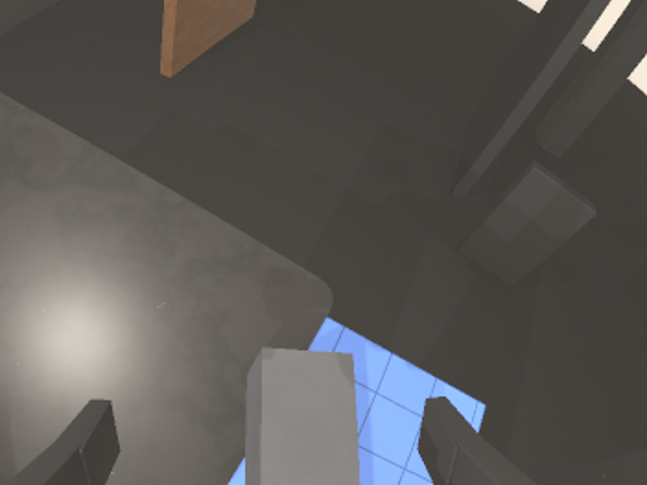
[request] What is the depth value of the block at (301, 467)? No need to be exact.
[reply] 18 cm
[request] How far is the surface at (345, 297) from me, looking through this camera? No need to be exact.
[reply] 124 cm
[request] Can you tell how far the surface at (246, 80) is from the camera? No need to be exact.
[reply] 164 cm
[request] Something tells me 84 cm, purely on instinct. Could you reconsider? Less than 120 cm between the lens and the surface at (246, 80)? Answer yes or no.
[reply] no
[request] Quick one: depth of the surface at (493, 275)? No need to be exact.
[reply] 147 cm
